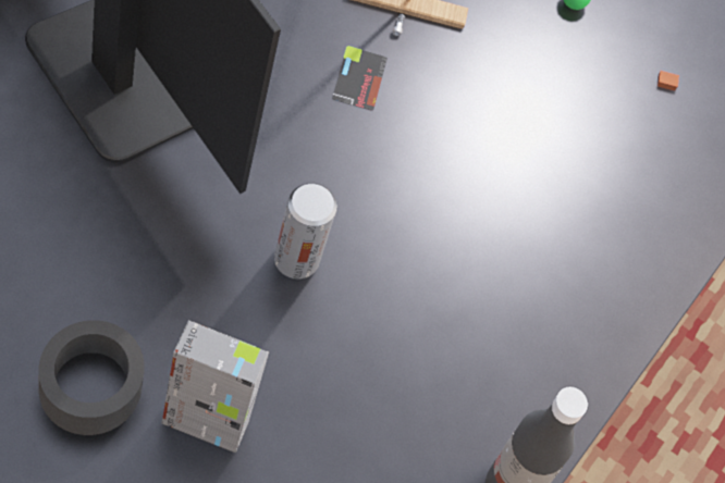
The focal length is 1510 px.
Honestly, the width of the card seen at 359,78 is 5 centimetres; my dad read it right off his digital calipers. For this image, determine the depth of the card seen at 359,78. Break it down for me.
Actual size ≈ 5.0 cm (from the question)
Edge pixels: (340, 72), (380, 84)
Apparent size = √((380 − 340)² + (84 − 72)²) = 42 px
Distance = focal length × actual size ÷ apparent size = 1510 × 5.0 ÷ 42 = 179.8 cm
